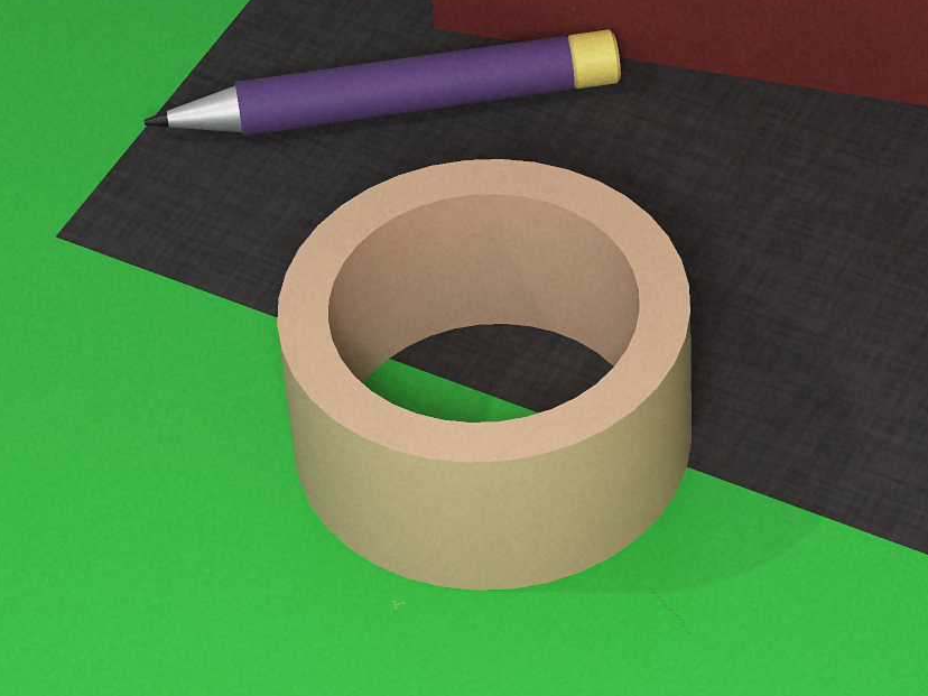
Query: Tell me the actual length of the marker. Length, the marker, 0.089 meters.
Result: 0.089 meters
